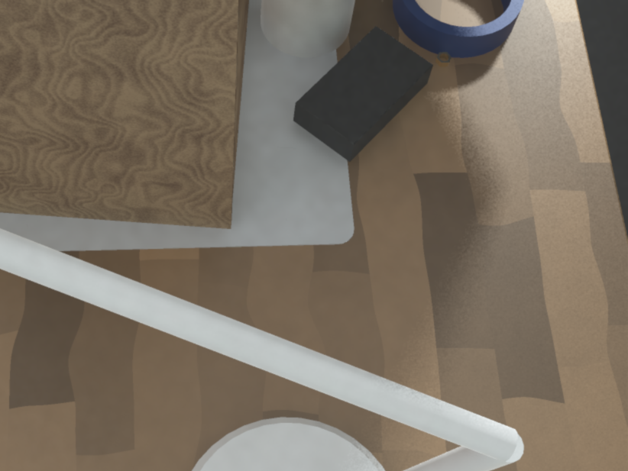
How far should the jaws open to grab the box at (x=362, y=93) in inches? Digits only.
2.2
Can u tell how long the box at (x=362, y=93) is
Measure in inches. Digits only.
3.7
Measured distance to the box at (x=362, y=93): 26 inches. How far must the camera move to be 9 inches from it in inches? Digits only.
17
